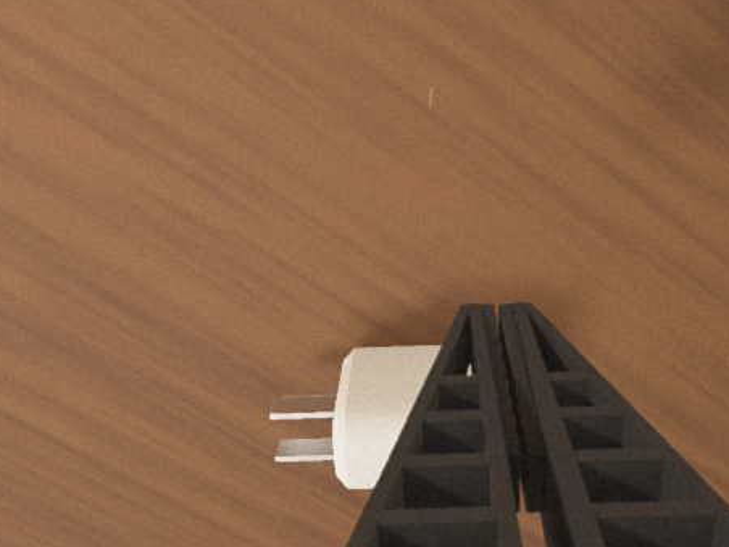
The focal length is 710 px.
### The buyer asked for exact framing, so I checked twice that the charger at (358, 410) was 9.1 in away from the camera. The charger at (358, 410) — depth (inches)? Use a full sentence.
Along the camera's viewing axis, the charger at (358, 410) is 9.1 in out.

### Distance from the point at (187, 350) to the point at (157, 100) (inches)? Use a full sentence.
Measured in 3D, the distance from the point at (157, 100) to the point at (187, 350) is 3.7 in.

